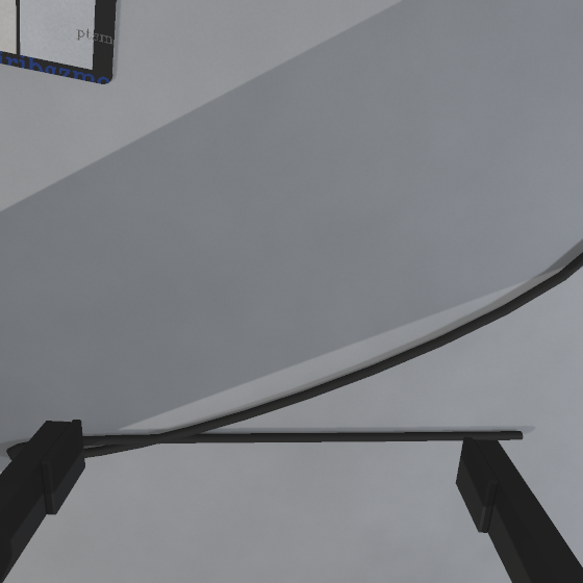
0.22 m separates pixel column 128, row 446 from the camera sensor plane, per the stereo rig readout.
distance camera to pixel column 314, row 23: 0.16 m
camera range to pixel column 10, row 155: 0.17 m
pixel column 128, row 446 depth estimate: 0.22 m
